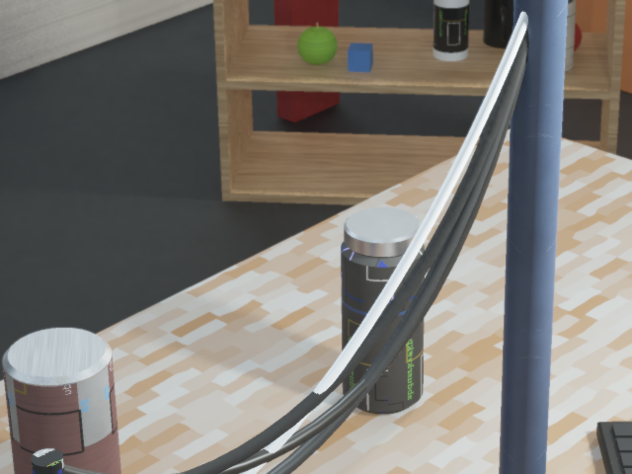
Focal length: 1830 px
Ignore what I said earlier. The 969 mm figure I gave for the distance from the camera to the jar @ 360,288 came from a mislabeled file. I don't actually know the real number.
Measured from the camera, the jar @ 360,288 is 1317 mm away.
